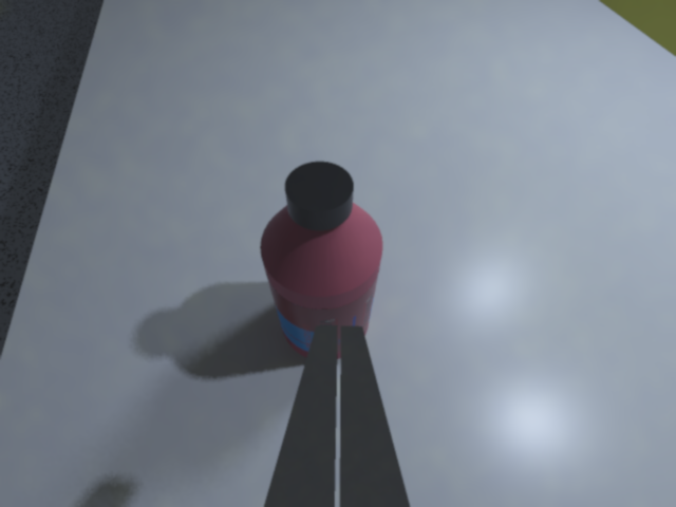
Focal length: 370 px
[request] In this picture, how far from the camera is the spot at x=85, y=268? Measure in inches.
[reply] 11.7
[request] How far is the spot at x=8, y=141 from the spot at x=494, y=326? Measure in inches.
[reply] 66.9
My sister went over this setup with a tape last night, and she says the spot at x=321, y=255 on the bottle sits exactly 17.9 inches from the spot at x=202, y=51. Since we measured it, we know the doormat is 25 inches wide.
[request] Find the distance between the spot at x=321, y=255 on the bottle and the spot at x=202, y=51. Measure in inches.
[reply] 17.9
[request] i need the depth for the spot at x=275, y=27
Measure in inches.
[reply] 21
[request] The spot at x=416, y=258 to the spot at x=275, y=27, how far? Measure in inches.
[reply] 16.7
